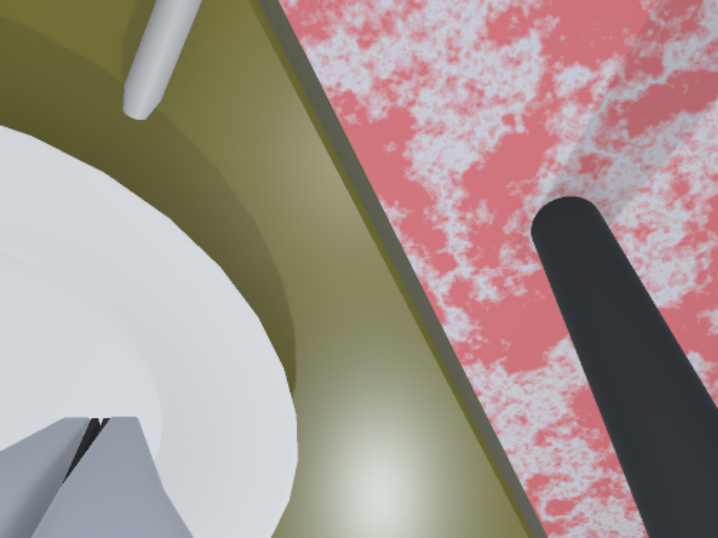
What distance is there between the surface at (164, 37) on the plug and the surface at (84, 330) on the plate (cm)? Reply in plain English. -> From the surface at (164, 37) on the plug to the surface at (84, 330) on the plate it is 11cm.
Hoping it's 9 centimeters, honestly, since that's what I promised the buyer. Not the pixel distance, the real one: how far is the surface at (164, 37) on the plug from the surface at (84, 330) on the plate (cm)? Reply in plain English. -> A straight line from the surface at (164, 37) on the plug to the surface at (84, 330) on the plate would be 11cm long.
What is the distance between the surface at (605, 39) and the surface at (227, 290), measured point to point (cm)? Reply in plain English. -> A string stretched from the surface at (605, 39) to the surface at (227, 290) would measure 69.4cm.
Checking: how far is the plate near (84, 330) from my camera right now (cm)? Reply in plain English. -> The plate near (84, 330) has a depth from the camera of 24.7cm.
